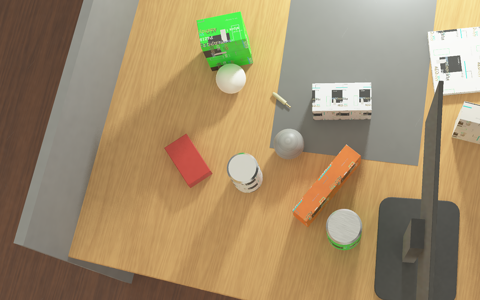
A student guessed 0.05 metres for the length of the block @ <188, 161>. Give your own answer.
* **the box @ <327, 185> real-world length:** 0.19 metres
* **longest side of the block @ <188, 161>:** 0.11 metres
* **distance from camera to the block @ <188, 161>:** 2.15 metres
